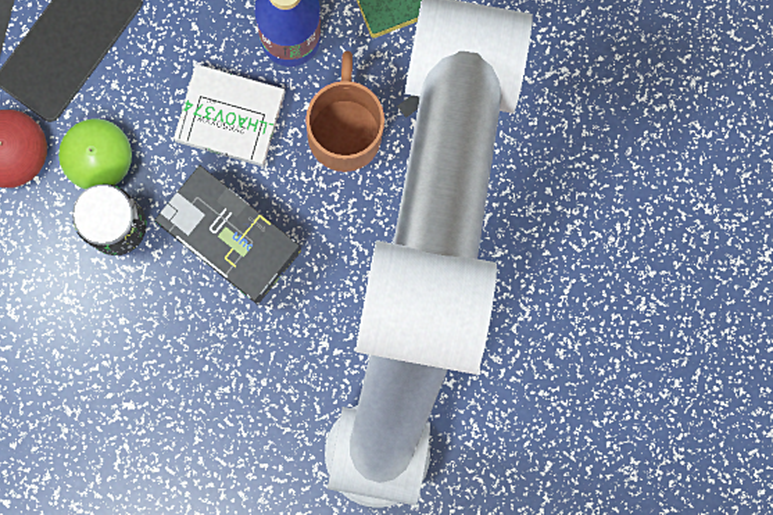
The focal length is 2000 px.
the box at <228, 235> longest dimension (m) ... 0.13
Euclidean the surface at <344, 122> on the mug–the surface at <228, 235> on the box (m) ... 0.18
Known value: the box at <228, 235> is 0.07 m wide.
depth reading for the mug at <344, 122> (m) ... 2.03
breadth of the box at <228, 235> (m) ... 0.07
